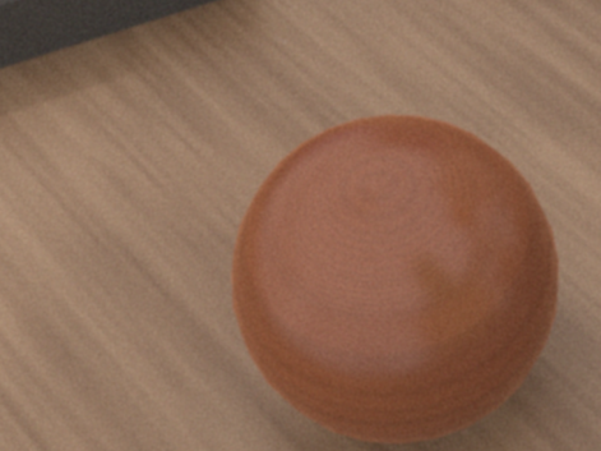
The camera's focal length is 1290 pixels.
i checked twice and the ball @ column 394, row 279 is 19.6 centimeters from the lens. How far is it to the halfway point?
9.8 centimeters.

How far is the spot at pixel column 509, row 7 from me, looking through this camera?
29.1 centimeters.

